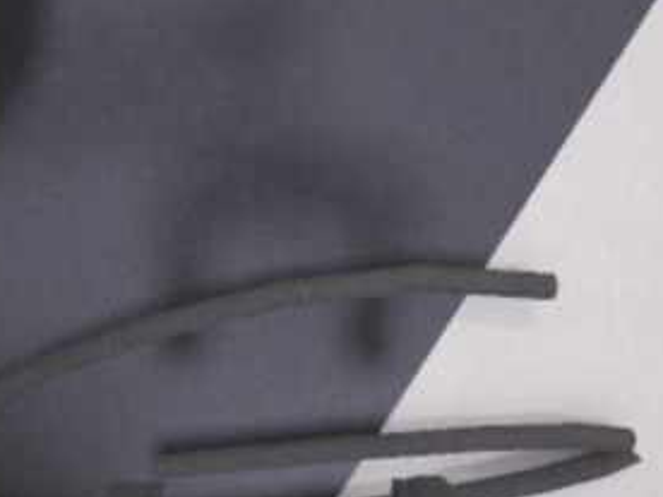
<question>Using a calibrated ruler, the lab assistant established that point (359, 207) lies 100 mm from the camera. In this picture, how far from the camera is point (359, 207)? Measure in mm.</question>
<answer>100 mm</answer>
